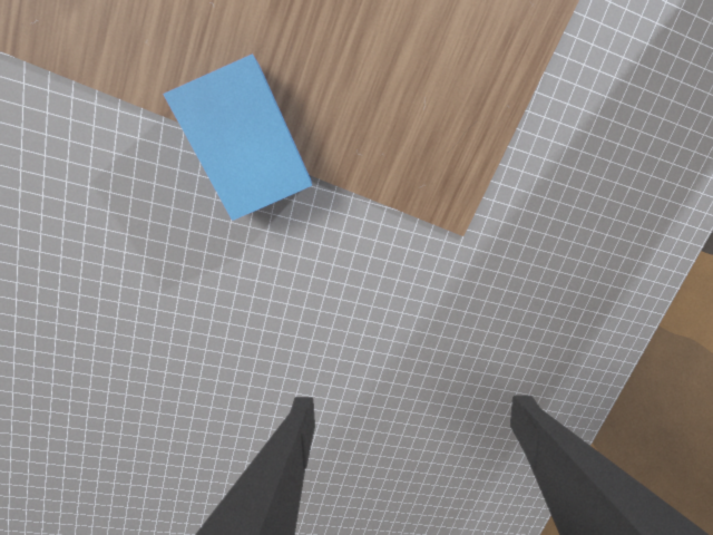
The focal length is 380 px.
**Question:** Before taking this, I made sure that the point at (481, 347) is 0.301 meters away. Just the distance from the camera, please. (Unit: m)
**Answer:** 0.301 meters

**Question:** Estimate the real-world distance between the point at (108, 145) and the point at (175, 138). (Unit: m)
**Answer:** 0.038 meters

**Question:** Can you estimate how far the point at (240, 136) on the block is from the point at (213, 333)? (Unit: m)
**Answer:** 0.14 meters

